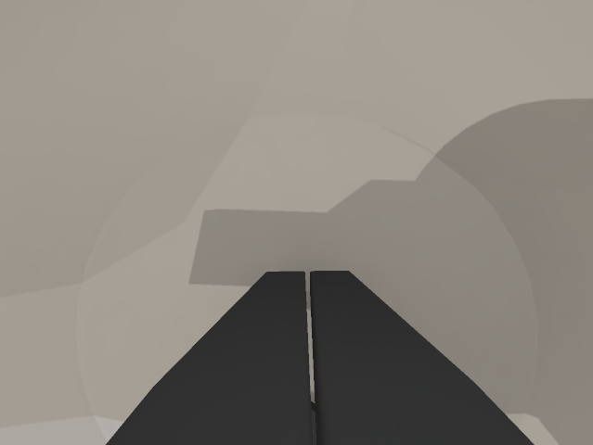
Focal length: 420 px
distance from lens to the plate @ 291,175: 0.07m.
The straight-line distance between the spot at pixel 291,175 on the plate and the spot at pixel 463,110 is 0.03m.
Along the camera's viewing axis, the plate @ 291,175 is 0.07m out.
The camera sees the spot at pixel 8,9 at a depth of 0.06m.
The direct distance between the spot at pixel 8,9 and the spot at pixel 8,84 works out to 0.01m.
